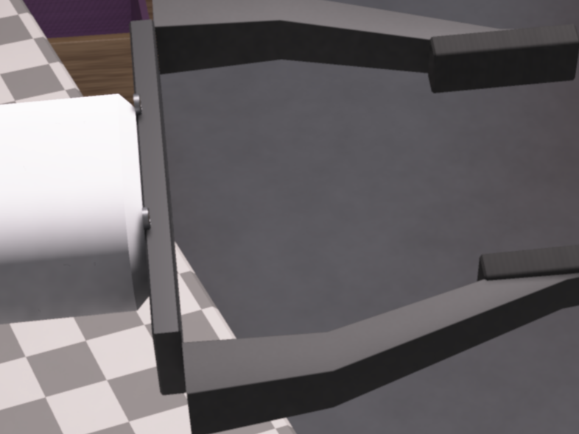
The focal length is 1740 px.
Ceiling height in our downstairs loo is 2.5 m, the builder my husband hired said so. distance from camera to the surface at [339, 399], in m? 0.37
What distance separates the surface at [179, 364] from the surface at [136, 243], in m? 0.03
